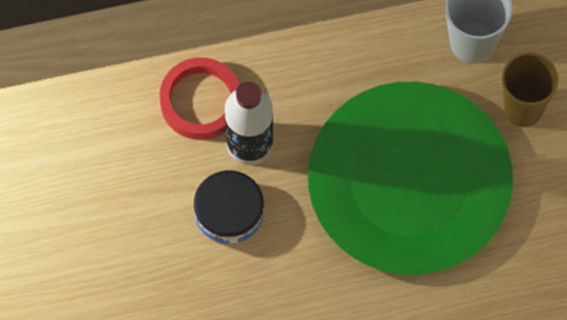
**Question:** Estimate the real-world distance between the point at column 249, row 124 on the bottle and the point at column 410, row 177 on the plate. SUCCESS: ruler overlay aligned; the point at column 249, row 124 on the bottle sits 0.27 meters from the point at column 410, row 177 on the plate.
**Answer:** 0.27 meters

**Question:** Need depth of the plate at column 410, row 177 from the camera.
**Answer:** 4.3 meters

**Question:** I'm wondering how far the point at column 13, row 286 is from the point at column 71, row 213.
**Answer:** 0.13 meters

